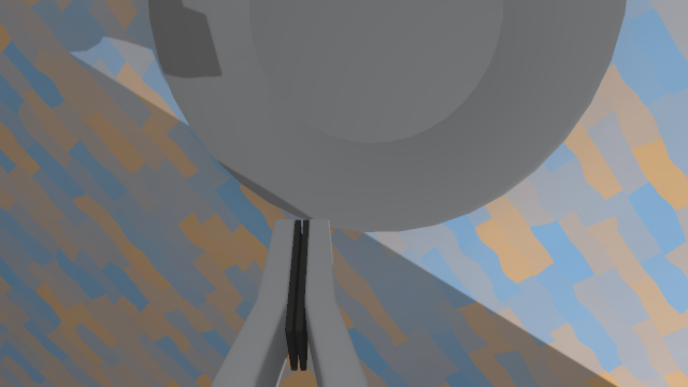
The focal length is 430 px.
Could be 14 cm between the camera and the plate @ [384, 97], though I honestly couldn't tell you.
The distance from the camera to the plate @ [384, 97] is 21 cm.
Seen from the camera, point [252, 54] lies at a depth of 21 cm.
